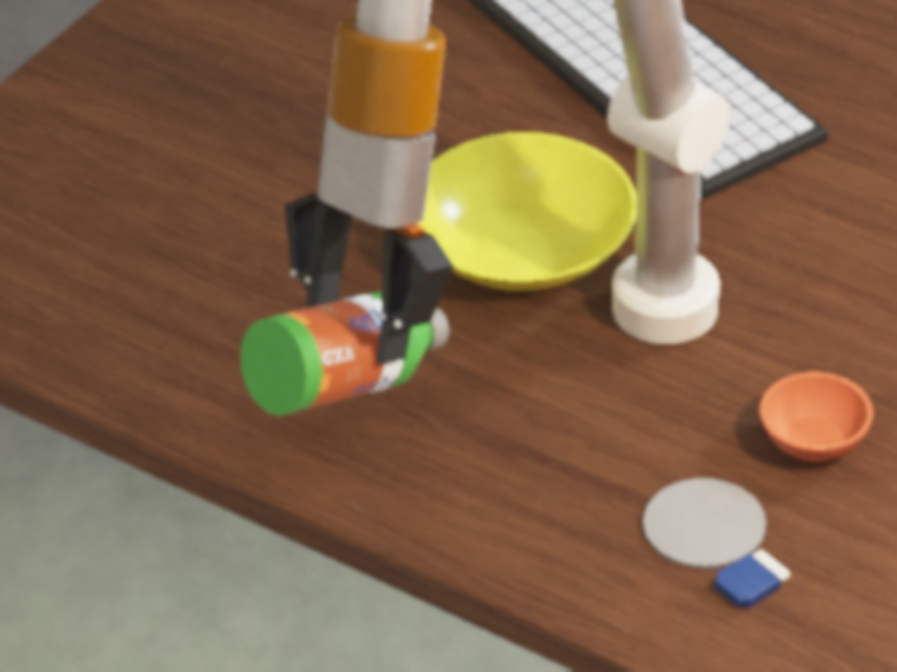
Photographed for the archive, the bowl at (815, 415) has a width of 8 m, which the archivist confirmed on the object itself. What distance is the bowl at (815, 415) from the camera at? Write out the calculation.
8 m can't be right, so I'll go by the picture.
True span ~ 7.9 cm
Opposite edges: (763, 417), (869, 417)
Span in pixels = 869 - 763 = 106 px
Focal length ~ 3650 px
Depth = focal length * true span / span in pixels = 3650 * 7.9 / 106 = 272.0 cm
